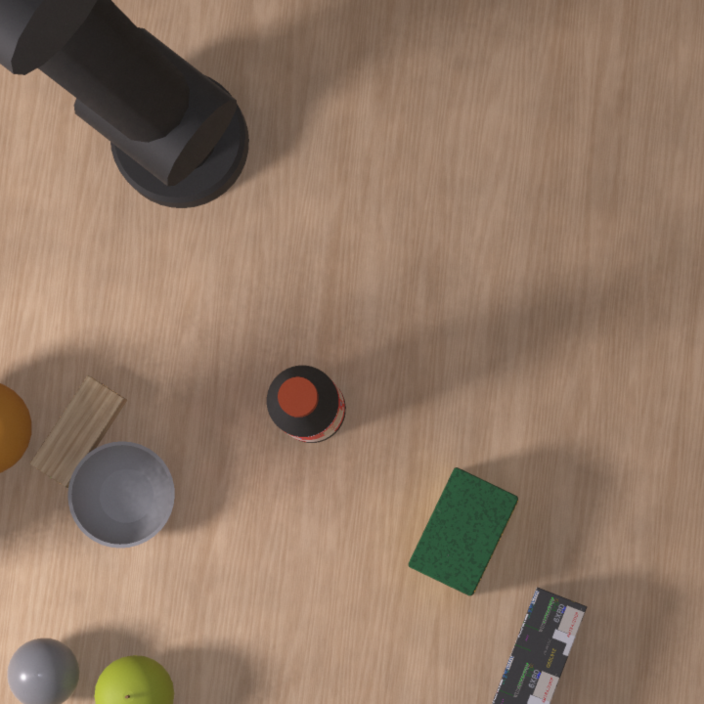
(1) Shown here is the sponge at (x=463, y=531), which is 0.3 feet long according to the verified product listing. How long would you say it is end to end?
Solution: 0.3 feet.
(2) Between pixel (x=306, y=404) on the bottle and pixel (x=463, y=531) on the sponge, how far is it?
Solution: Straight line: 0.6 feet.
